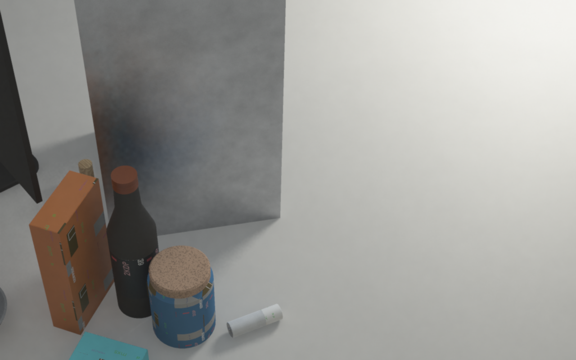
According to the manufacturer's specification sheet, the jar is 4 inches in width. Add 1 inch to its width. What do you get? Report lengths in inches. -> That comes to 5 inches.
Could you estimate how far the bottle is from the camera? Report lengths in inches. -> 60 inches.
